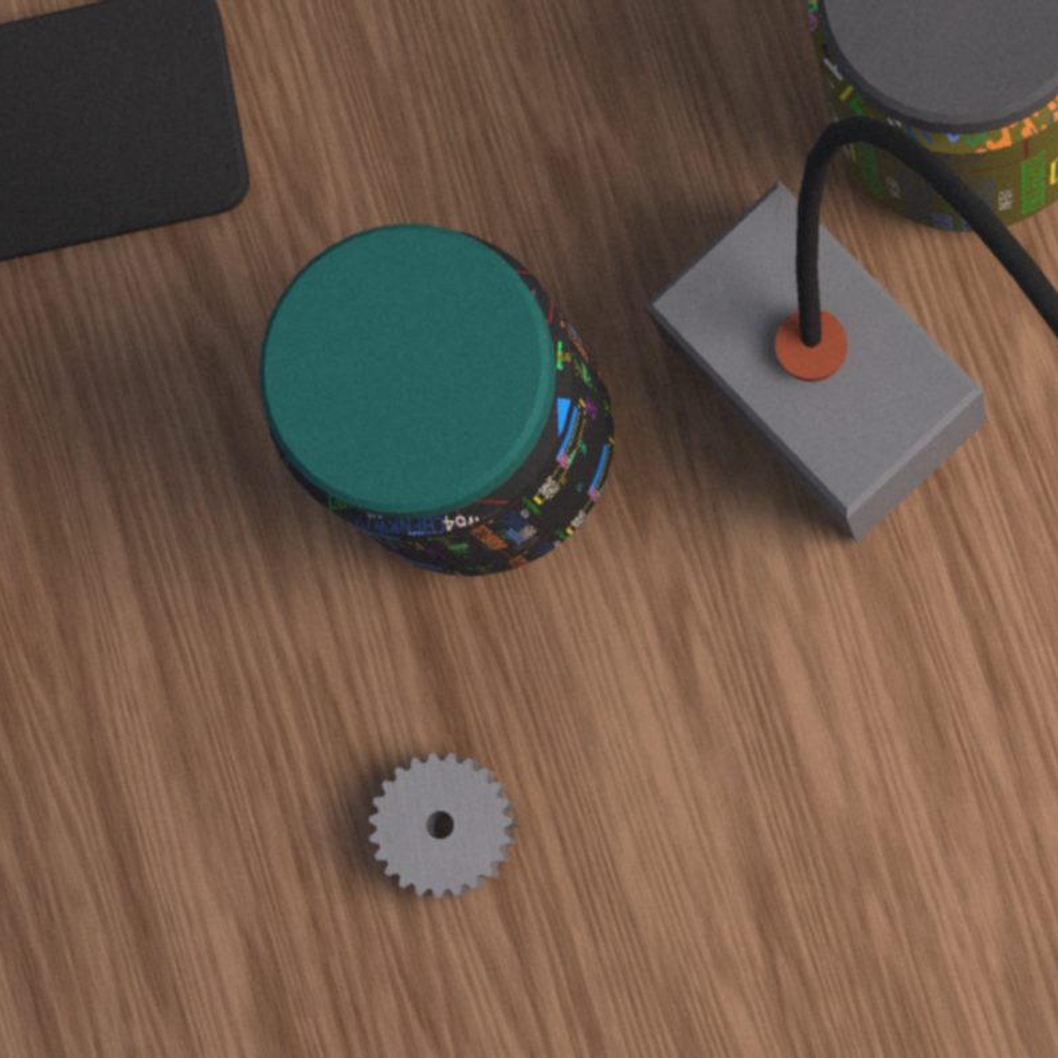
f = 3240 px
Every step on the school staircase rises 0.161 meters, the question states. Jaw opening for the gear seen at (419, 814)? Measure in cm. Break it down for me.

Distance ≈ 95.0 cm
Opposite edges: (376, 826), (516, 826)
Apparent size = 516 - 376 = 140 px
Actual size = distance · apparent size / focal length = 95.0 · 140 / 3240 = 4.1 cm
